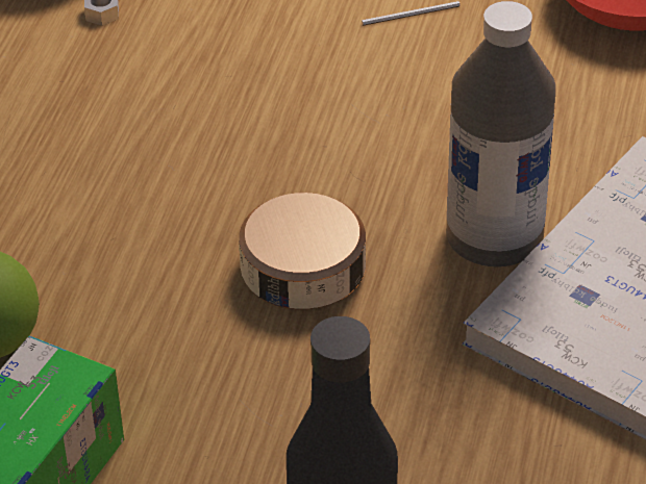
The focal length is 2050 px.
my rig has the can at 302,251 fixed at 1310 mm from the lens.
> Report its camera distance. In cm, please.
131cm
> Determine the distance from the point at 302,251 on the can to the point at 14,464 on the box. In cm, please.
around 25.8cm
